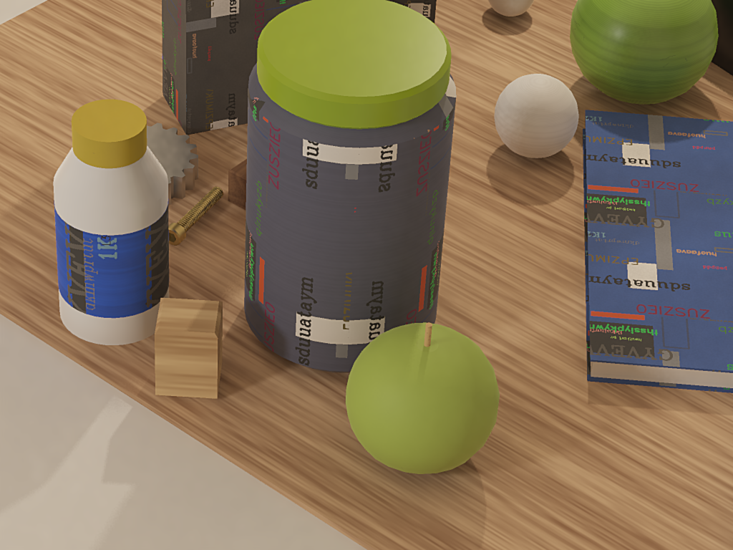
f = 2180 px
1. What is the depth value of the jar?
It's 84.1 centimetres away.
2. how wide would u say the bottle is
Something like 4.6 centimetres.
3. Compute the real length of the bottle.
10.6 centimetres or so.
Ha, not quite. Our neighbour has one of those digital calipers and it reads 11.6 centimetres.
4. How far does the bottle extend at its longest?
That's given as 11.6 centimetres.
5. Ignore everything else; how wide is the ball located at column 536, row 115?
4.3 centimetres
